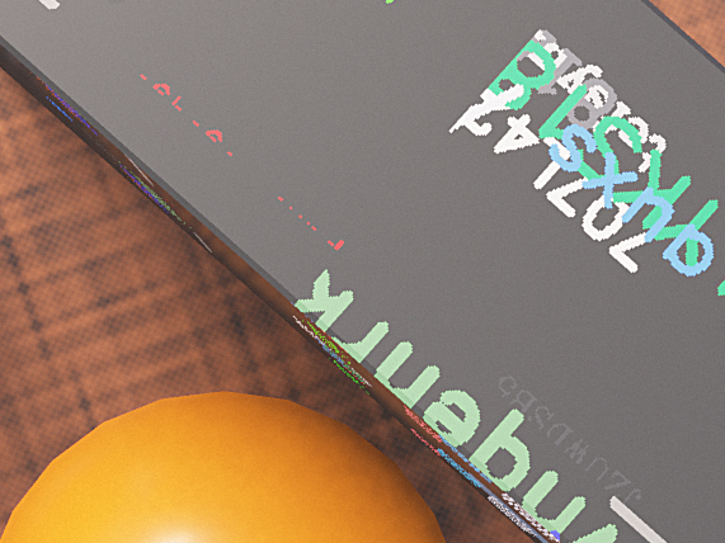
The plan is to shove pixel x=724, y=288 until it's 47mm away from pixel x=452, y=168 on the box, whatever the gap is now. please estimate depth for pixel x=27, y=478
About 679mm
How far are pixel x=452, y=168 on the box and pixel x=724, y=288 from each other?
About 37mm
